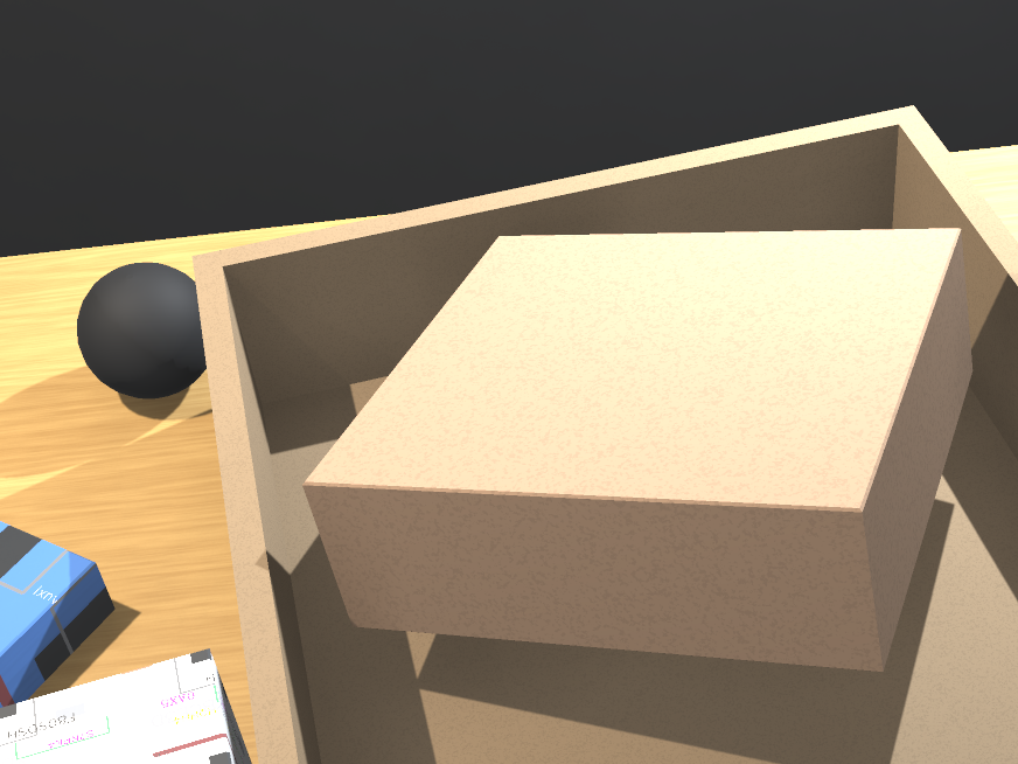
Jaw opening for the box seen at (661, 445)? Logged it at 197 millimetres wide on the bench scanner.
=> 197 millimetres
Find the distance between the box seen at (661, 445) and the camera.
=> 504 millimetres
